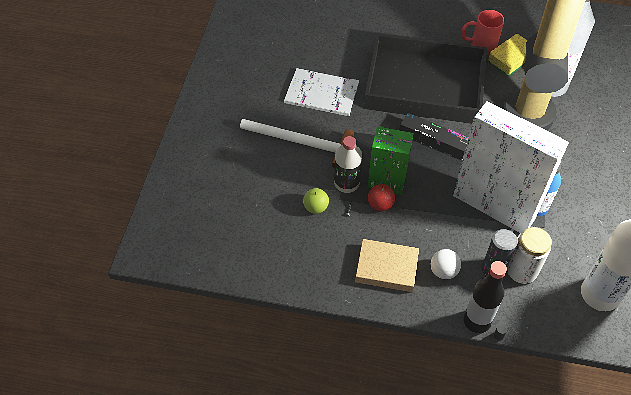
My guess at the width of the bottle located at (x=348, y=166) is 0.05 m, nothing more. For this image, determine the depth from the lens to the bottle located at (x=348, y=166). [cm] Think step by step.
Actual size: about 6.2 cm
Opposite edges: (334, 163), (361, 165)
Size in pixels = sqrt((361 - 334)^2 + (165 - 163)^2) = 27 px
Focal length: about 780 px
Distance from the camera = focal length * actual size / size in pixels = 780 * 6.2 / 27 = 179.1 cm
